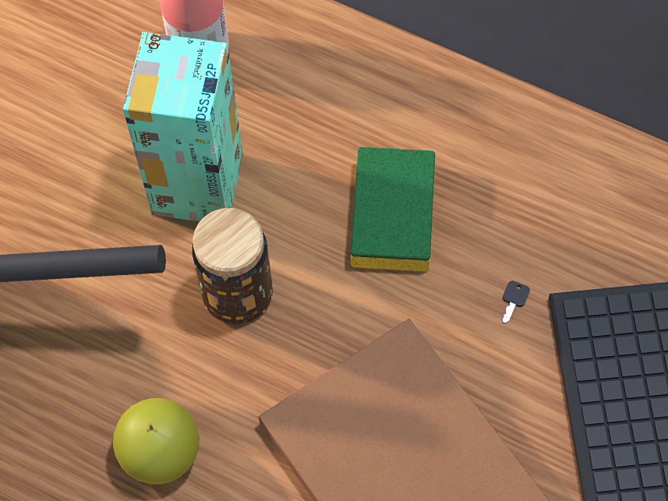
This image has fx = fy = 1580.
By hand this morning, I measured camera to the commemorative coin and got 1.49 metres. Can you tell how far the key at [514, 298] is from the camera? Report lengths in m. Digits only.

1.35

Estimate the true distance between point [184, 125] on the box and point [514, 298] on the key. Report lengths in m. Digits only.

0.33

